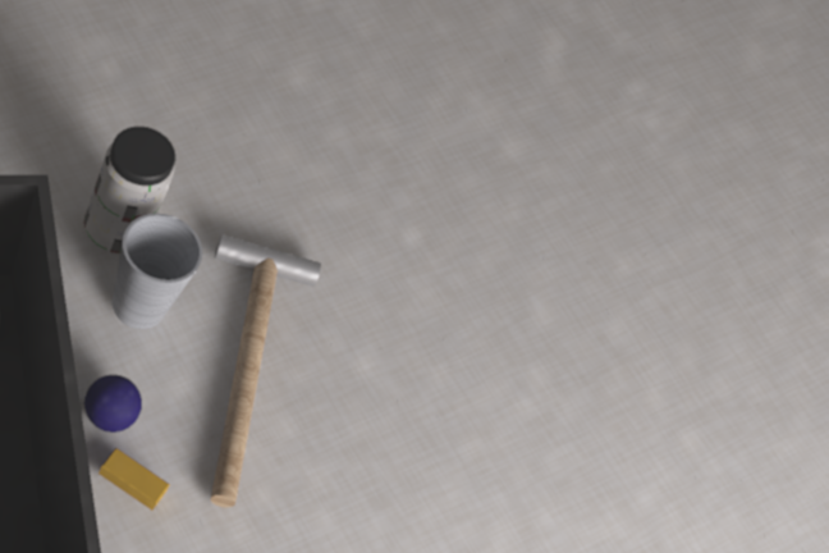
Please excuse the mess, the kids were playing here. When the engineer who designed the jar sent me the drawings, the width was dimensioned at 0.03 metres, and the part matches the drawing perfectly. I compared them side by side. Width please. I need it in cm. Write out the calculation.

Physical size = 3.0 cm (from the question)
There's nothing to calculate: the width is 3.0 cm.
